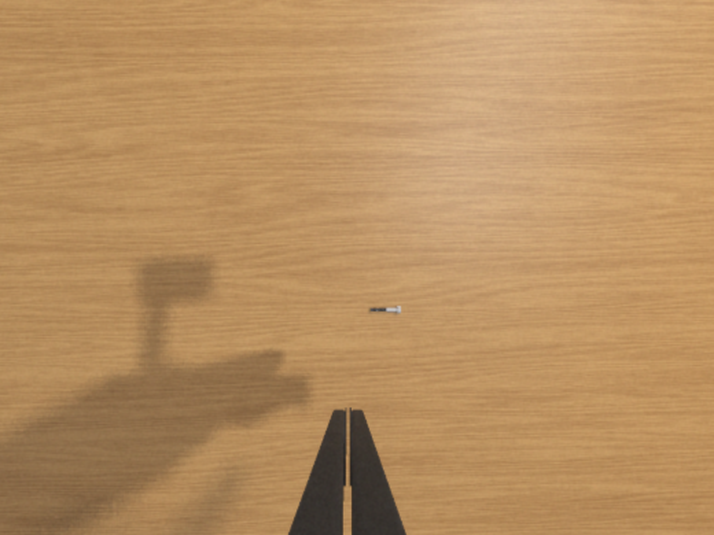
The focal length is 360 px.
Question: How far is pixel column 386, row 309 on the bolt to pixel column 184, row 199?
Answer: 166 mm

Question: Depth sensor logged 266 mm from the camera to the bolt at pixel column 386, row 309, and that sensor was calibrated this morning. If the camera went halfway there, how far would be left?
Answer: 133 mm

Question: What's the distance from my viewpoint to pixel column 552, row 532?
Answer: 298 mm

